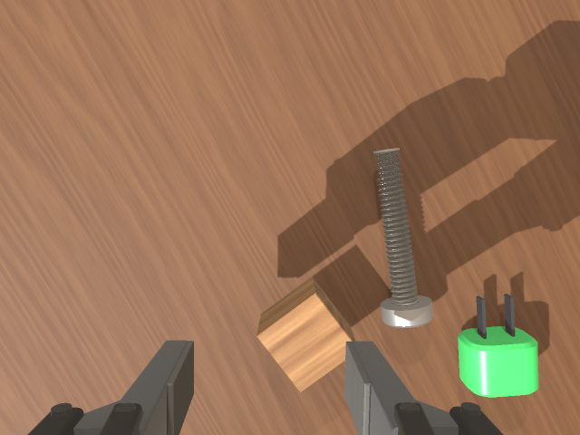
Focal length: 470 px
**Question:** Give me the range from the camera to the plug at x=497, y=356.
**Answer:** 0.2 metres

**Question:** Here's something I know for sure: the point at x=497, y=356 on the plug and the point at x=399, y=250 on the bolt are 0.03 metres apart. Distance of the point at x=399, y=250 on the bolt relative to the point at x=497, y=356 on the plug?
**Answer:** 0.03 metres

